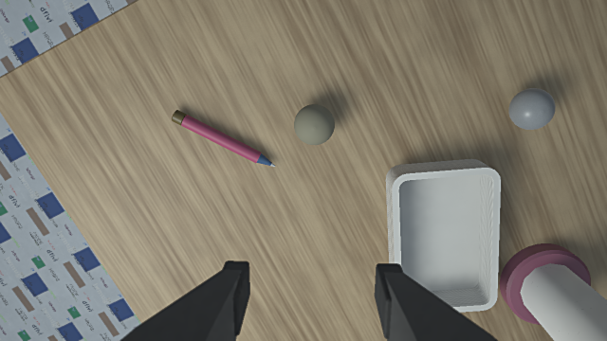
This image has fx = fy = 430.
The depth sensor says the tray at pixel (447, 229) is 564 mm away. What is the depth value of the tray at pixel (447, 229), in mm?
It's 564 mm.
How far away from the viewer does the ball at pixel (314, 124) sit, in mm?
487 mm from the camera.
